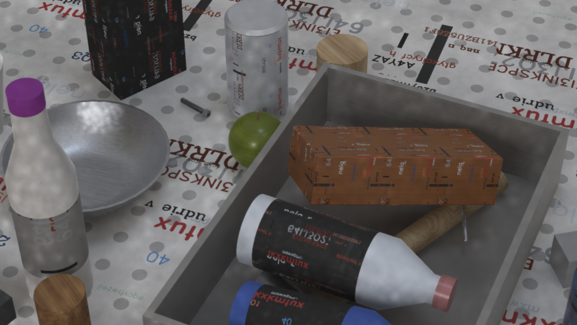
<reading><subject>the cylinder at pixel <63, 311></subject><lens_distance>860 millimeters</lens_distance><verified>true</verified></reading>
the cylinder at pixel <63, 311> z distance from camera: 860 millimeters
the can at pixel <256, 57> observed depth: 1045 millimeters
